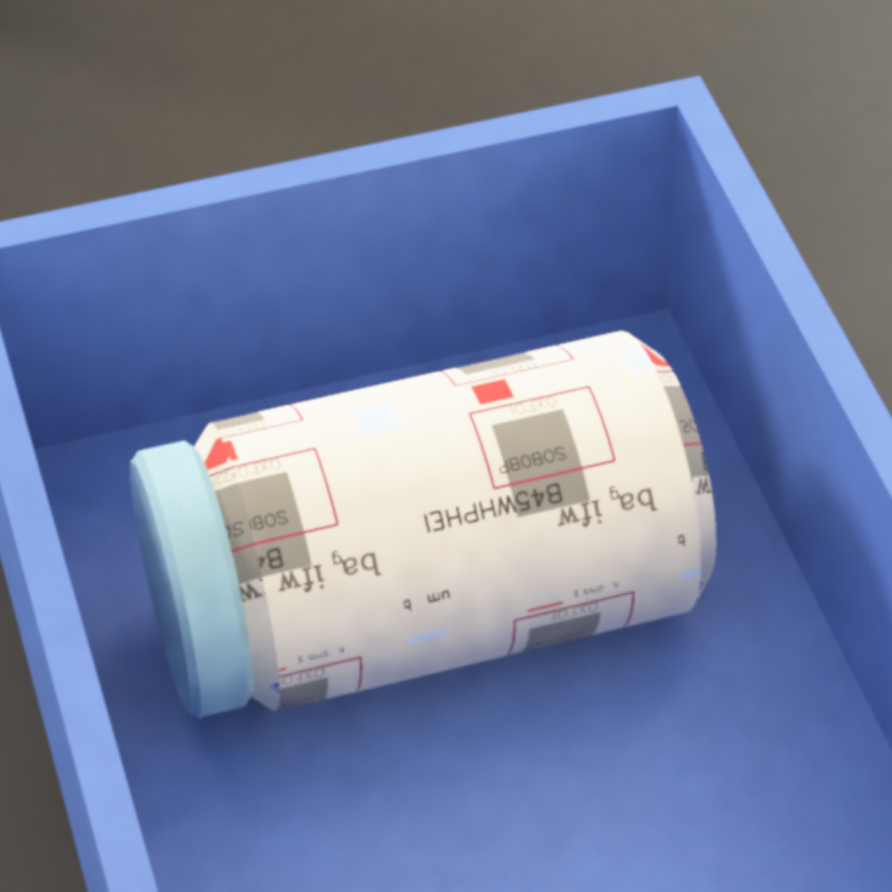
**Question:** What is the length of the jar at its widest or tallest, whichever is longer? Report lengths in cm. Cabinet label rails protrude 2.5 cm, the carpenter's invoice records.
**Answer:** The true length of the jar, not its pixel size, is 13.3 cm.

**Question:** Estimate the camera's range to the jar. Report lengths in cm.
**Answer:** Along the camera's viewing axis, the jar is 71.1 cm out.

